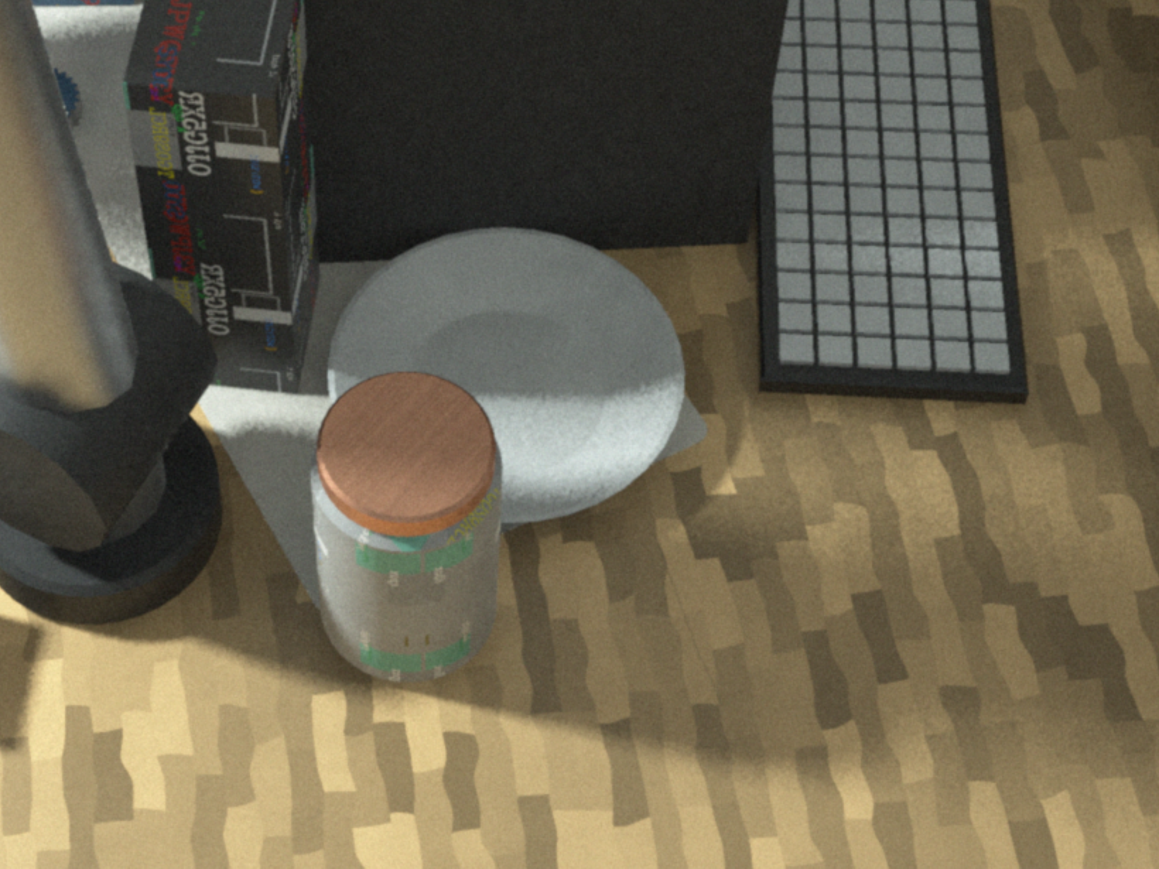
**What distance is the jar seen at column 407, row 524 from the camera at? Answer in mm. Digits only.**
1044

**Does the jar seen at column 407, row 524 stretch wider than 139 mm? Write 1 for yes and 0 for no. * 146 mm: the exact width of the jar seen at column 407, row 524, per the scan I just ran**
1

